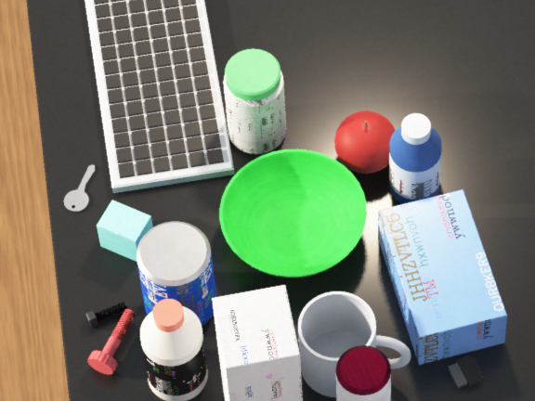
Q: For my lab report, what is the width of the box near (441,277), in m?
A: 0.1
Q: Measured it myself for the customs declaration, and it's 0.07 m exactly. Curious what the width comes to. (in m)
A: 0.07
